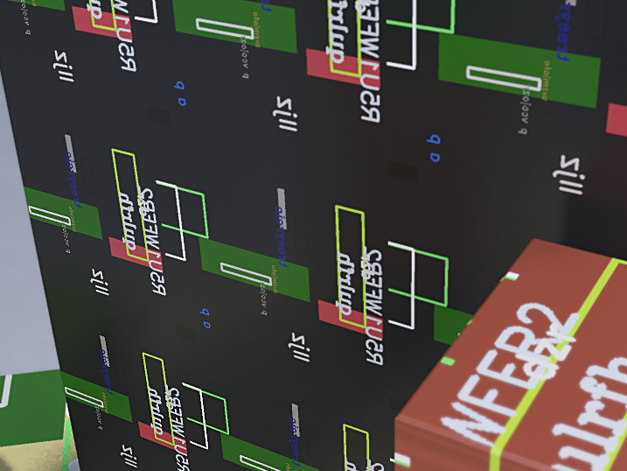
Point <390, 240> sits 28.9 centimeters from the camera.
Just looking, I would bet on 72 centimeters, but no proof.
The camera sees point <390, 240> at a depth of 28.9 centimeters.
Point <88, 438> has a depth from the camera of 40.8 centimeters.
